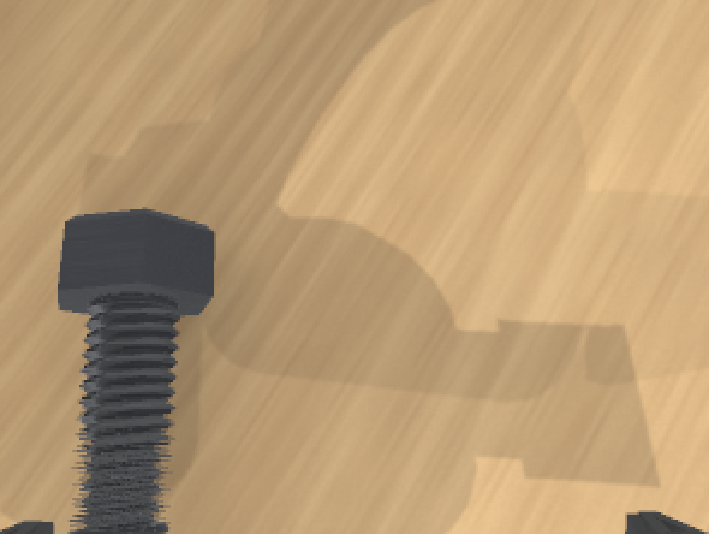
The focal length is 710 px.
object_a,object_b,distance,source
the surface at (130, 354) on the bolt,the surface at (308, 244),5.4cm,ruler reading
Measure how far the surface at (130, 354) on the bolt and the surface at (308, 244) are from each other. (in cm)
5.4
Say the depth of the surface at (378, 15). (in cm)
21.1
